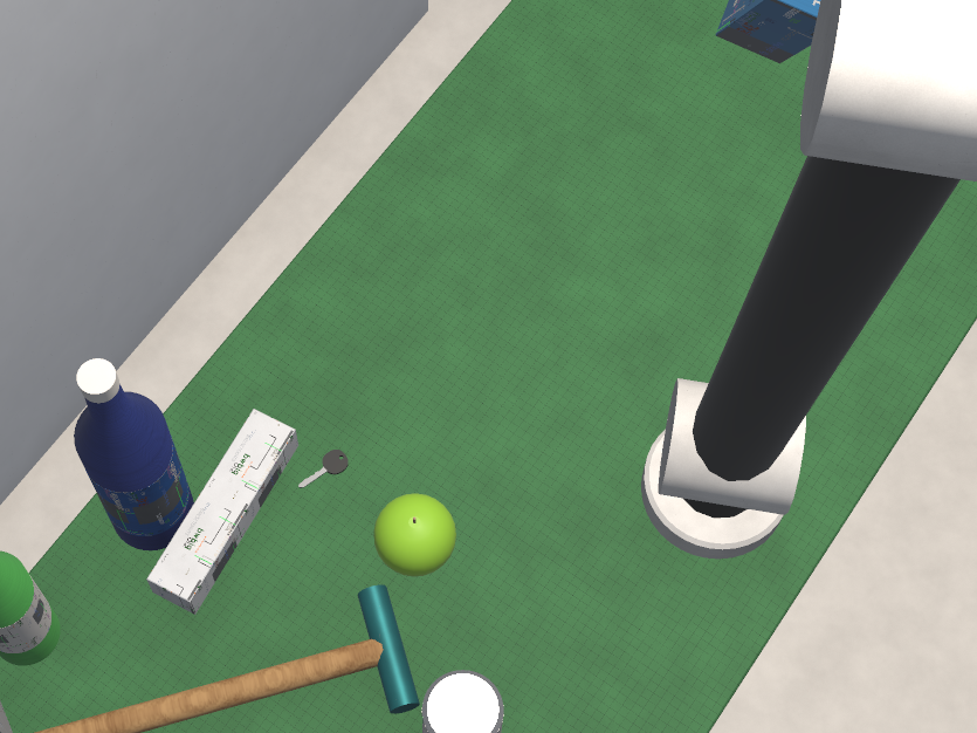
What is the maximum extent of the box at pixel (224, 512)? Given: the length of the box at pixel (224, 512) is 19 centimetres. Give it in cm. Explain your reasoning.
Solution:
Actual size = 19.0 cm (given)
So the length is 19.0 cm.
